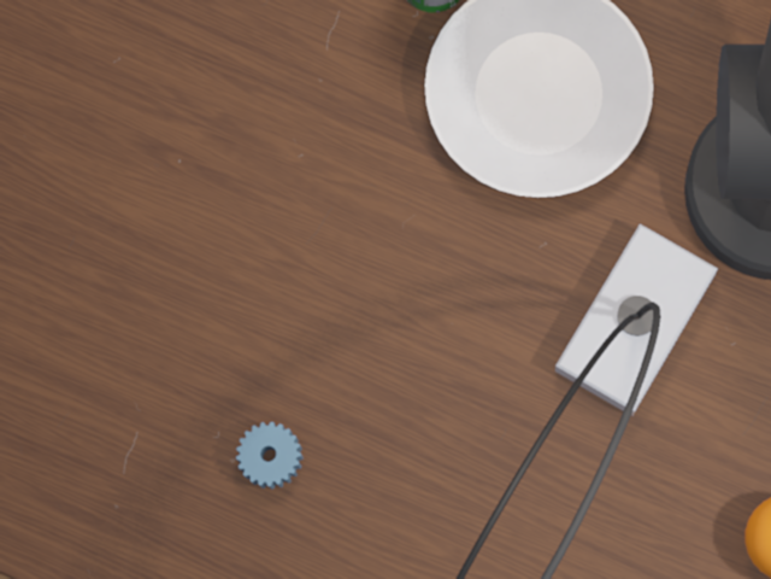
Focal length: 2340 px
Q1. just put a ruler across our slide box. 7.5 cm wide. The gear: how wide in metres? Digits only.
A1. 0.05

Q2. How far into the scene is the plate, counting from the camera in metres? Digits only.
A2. 1.79

